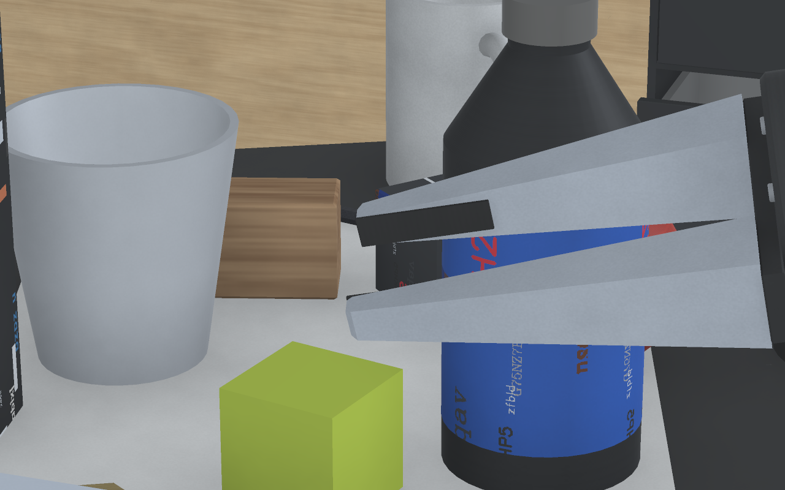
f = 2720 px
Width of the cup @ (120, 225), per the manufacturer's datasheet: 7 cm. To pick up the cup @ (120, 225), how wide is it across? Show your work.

Physical size ≈ 7.0 cm (from the question)
There's nothing to calculate: the width is 7.0 cm.
